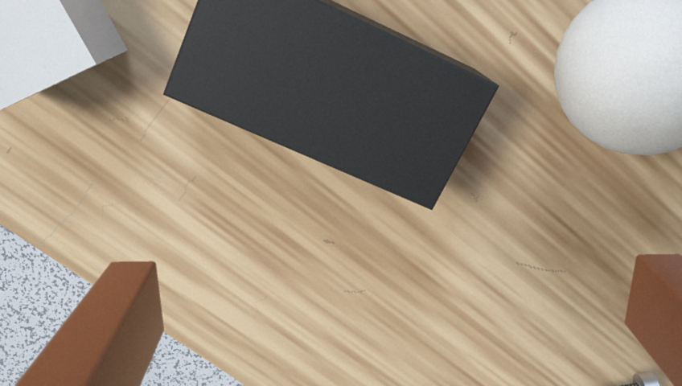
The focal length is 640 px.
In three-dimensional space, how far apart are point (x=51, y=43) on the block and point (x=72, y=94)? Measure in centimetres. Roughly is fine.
4 cm
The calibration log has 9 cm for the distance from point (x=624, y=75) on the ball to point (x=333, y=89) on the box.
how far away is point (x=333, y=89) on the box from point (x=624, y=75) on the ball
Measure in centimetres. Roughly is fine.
9 cm
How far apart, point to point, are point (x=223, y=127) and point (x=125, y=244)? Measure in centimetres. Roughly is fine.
7 cm
